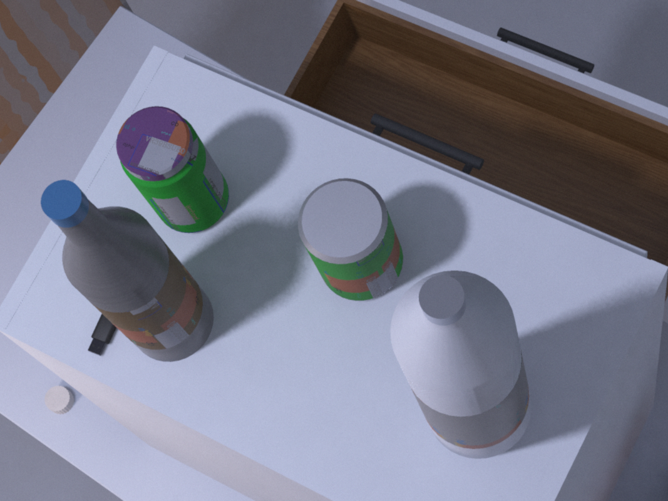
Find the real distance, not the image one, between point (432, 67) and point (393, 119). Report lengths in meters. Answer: roughly 0.08 metres
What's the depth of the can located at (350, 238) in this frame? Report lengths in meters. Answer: Maybe 1.27 metres.
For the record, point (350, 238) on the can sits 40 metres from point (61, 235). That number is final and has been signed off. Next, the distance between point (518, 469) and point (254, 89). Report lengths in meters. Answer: ~0.44 metres
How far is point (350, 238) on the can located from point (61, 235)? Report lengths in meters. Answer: It looks closer to 0.31 metres, so I'd double-check that 40 metres.
